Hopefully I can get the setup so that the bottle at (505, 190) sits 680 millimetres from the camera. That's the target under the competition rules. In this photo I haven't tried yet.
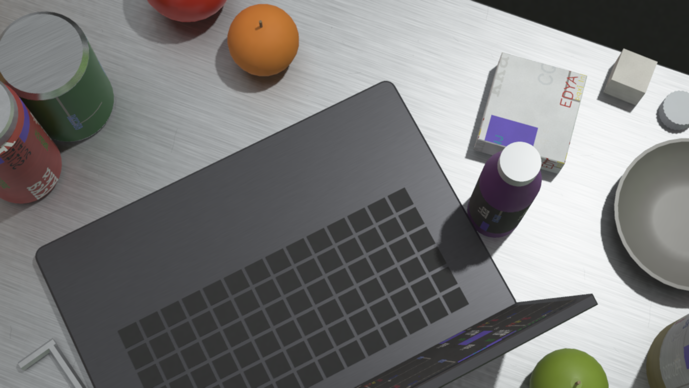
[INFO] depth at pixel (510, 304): 921 millimetres.
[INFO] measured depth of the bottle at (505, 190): 838 millimetres.
